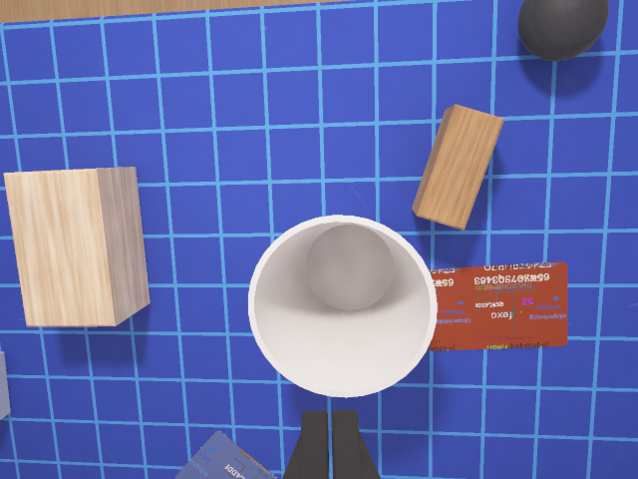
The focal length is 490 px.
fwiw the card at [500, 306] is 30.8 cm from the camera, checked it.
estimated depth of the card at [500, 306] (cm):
30.8
